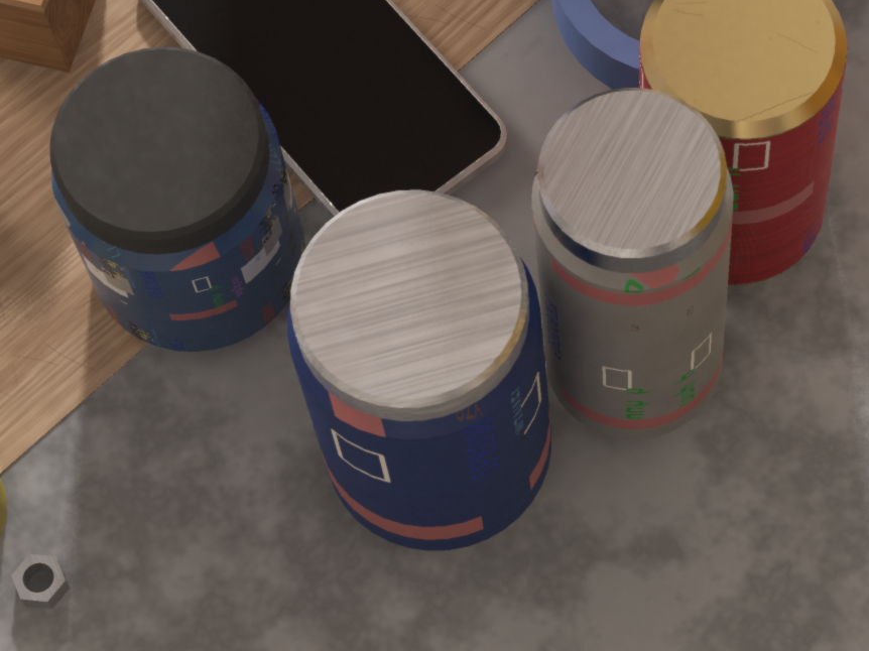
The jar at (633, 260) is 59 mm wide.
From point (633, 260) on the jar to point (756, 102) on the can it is 82 mm.
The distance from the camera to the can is 866 mm.
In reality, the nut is 17 mm wide.
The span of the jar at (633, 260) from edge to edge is 59 mm.
